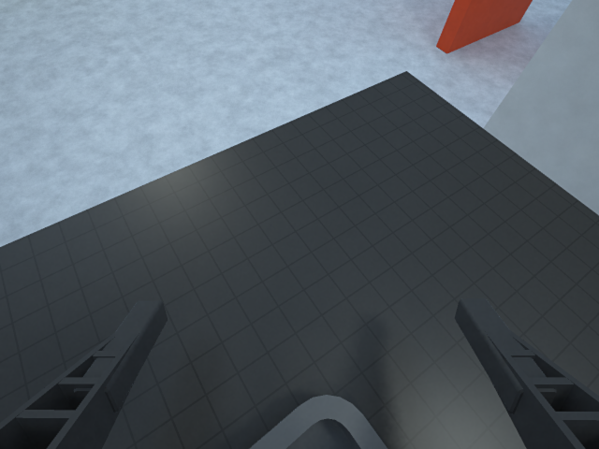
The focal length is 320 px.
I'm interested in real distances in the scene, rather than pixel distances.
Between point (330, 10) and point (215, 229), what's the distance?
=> 185.1cm
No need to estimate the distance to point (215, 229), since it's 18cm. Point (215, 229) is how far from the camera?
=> 18cm
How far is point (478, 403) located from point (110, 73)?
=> 164.3cm
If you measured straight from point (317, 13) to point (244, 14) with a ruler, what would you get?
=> 37.7cm
